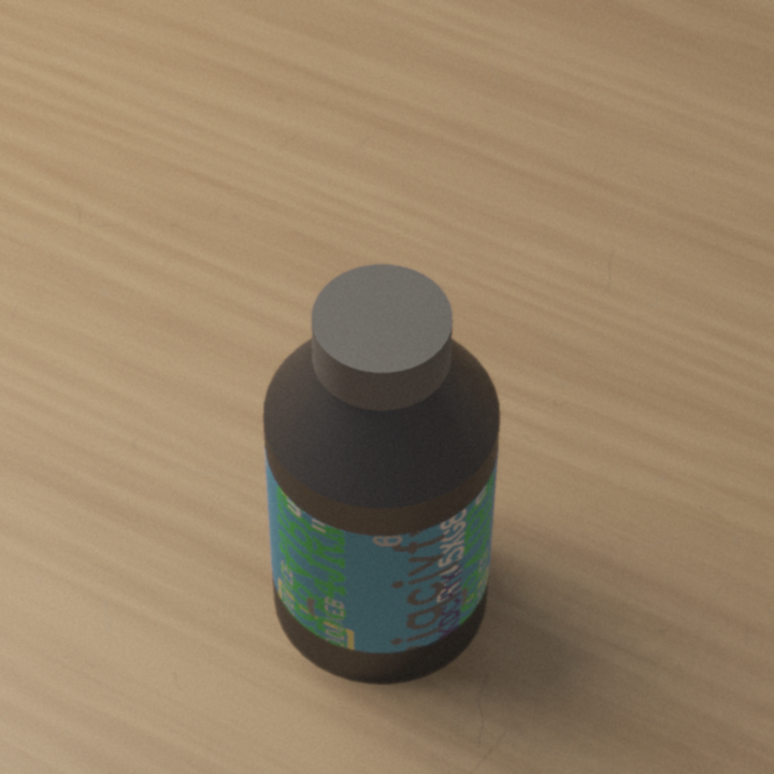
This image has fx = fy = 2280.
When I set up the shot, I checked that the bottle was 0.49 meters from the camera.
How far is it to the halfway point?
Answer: 0.245 meters
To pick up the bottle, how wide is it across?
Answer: roughly 0.051 meters
